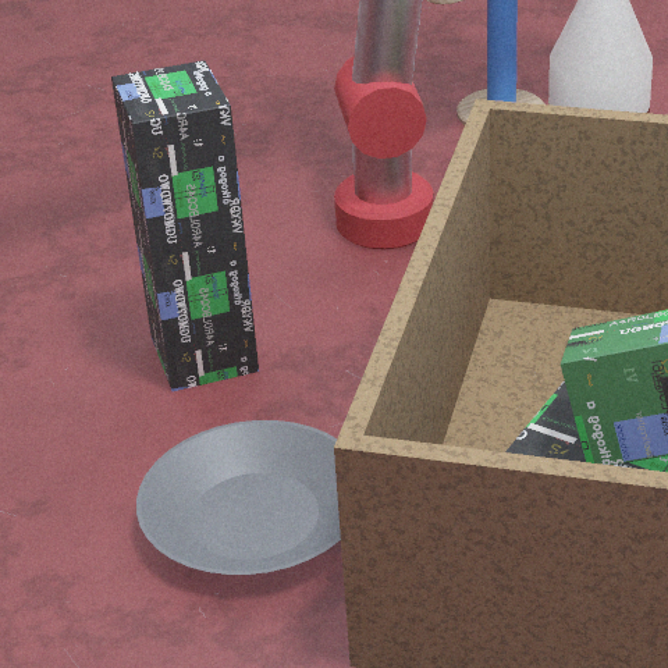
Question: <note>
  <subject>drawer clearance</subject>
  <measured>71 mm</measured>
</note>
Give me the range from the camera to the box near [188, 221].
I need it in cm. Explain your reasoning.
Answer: True size: about 23.2 cm
Opposite edges: (167, 67), (215, 380)
Size in pixels = sqrt((215 - 167)^2 + (380 - 67)^2) = 317 px
Focal length: about 1590 px
Depth = focal length * true size / size in pixels = 1590 * 23.2 / 317 = 116.4 cm
